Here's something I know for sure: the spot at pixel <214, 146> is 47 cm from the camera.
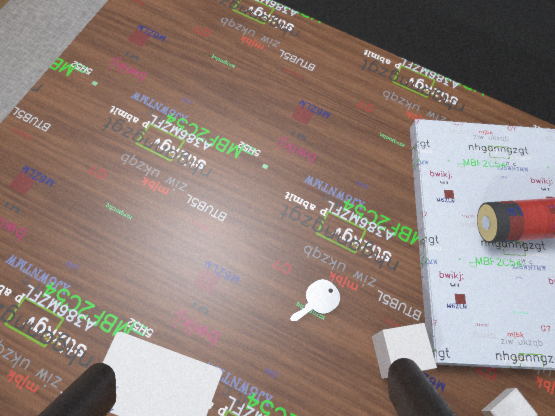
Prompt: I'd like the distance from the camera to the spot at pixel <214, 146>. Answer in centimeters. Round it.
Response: 47 cm

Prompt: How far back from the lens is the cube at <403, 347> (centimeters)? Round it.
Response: approximately 38 cm

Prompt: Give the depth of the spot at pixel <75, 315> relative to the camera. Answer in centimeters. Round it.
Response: approximately 40 cm

